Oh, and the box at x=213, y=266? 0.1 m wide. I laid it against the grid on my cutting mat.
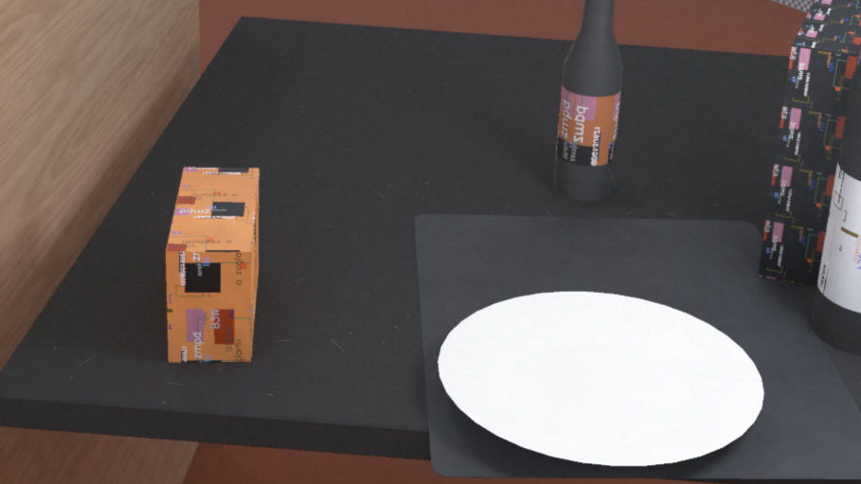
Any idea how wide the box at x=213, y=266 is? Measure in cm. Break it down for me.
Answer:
True span ≈ 10.0 cm (as stated)
No estimate is needed, so the answer is 10.0 cm.
